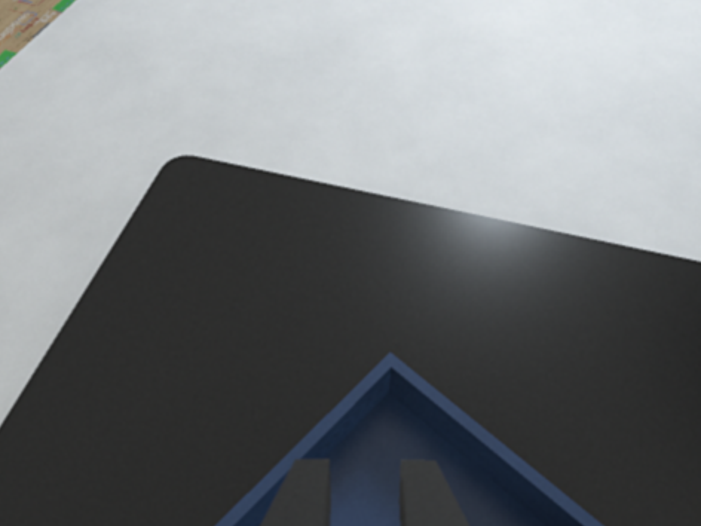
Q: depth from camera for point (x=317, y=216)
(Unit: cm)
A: 33.3 cm
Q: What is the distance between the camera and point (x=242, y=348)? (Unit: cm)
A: 28.5 cm
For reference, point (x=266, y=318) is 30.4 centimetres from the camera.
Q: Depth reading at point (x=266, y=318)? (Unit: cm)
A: 30.4 cm
